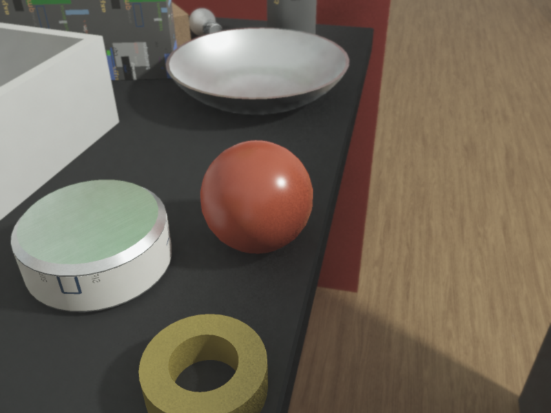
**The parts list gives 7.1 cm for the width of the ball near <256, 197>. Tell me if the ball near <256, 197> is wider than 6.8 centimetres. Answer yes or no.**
Yes

